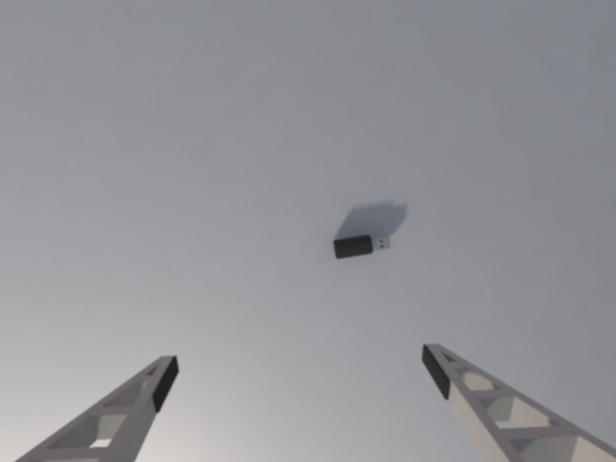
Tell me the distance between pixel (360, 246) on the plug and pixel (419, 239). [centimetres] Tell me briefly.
About 4.4cm apart.
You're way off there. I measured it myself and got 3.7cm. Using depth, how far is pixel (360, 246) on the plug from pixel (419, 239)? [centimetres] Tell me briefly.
Based on your figure, 3.7cm.
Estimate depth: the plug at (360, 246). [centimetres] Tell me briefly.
Depth: 18.5cm.
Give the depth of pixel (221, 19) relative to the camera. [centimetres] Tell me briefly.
The camera is 17cm from pixel (221, 19).
